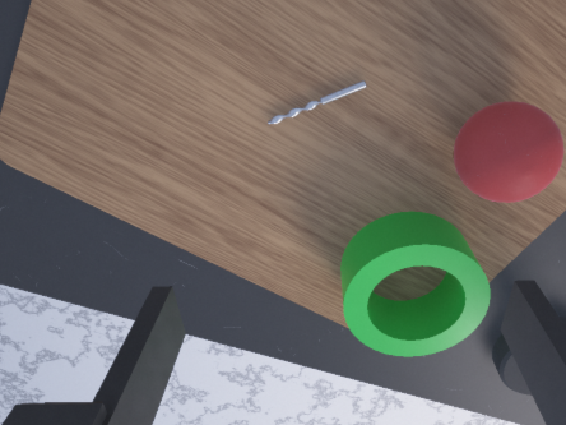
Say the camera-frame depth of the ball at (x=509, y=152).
Approximately 8.9 in
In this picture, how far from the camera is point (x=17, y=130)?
Approximately 12.4 in
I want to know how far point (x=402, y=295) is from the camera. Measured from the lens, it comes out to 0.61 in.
I think there's been a mix-up: it looks like 14.3 in, not 0.61 in.
